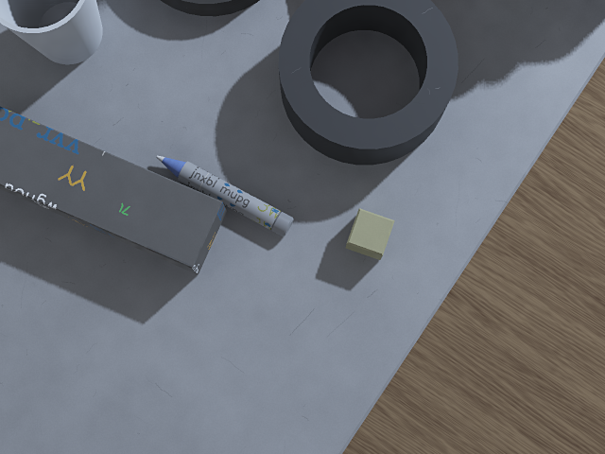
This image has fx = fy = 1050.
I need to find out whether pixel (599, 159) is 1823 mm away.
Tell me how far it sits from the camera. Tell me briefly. Pixel (599, 159) sits about 1586 mm away.
